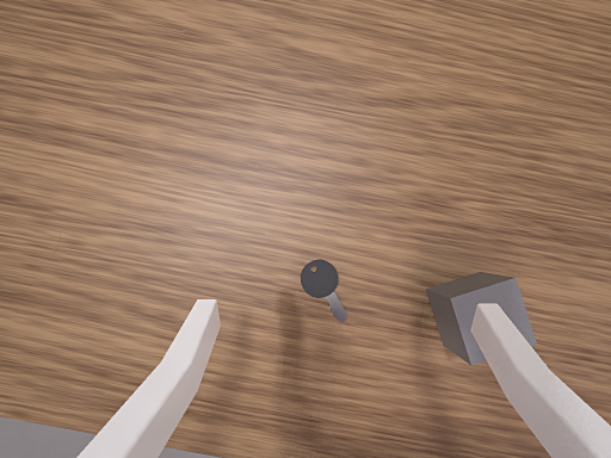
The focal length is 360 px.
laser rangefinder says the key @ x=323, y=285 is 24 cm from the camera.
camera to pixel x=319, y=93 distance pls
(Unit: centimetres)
24.7

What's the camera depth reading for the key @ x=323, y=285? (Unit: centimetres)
24

